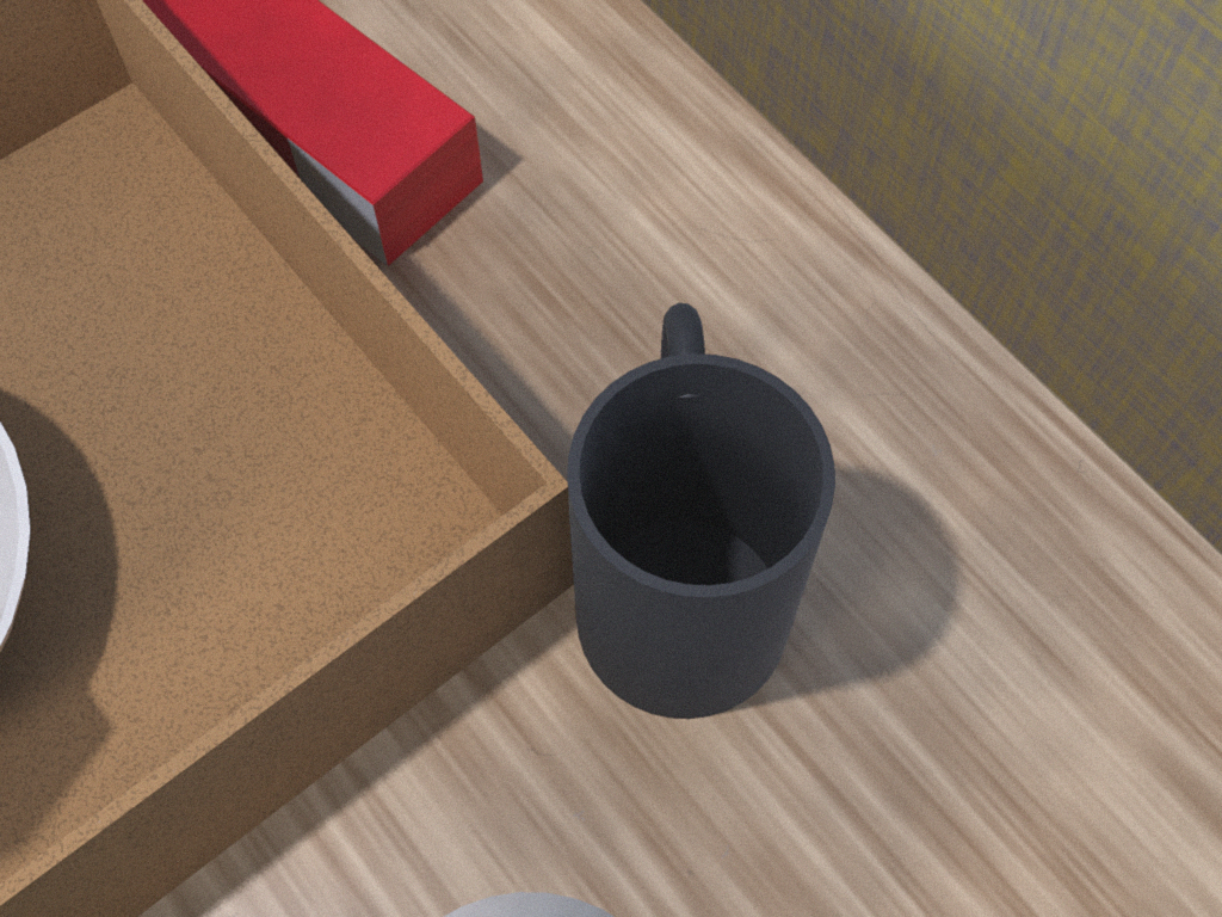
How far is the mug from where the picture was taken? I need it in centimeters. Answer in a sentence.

I'd say 47.2 cm.

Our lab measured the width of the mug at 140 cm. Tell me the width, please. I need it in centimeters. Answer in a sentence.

Roughly 6.4 cm. The 140 cm figure must have the wrong number or unit.

